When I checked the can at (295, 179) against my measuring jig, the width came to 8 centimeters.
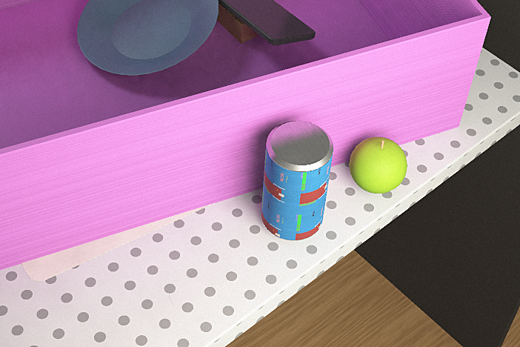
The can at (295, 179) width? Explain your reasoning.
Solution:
True size ≈ 8.0 cm (given)
There's nothing to calculate: the width is 8.0 cm.
